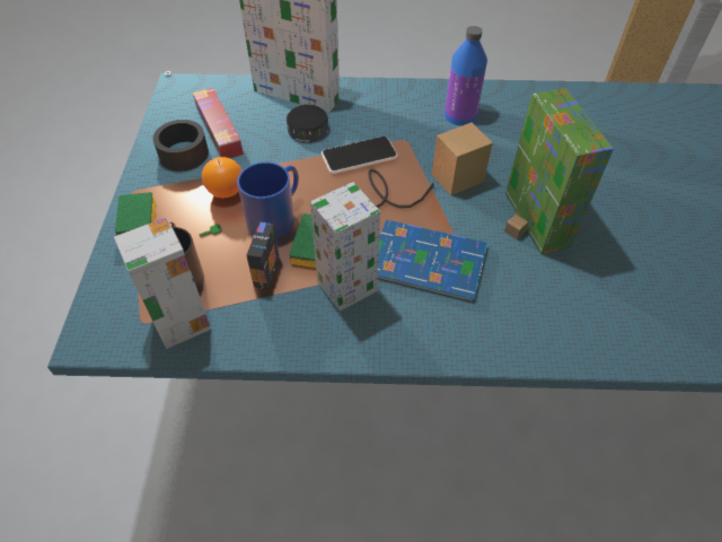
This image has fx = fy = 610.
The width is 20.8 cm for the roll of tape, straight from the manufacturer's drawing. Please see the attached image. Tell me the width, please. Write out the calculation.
True size = 20.8 cm (from the question)
No estimate is needed, so the answer is 20.8 cm.
